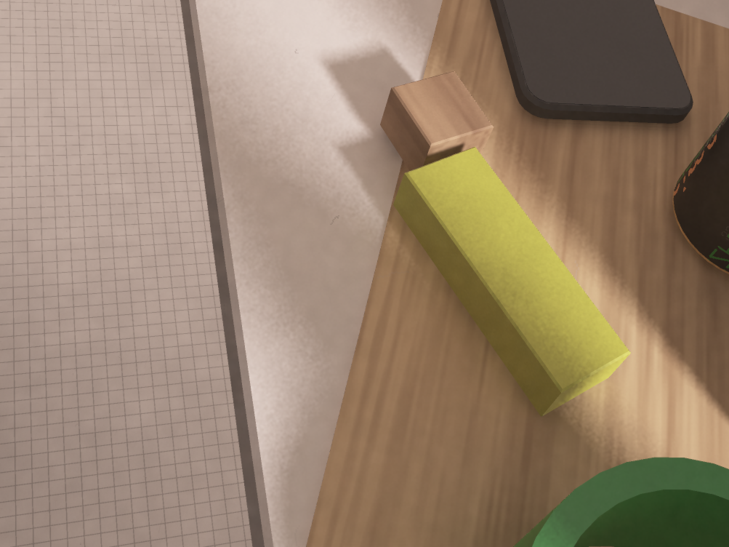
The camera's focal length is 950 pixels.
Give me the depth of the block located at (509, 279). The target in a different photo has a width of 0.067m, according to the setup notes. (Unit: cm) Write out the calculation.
True size ≈ 3.3 cm
Opposite edges: (464, 305), (549, 245)
Size in pixels = √((549 − 464)² + (305 − 245)²) = 104 px
Distance from the camera = focal length × true size / size in pixels = 950 × 3.3 / 104 = 30.1 cm
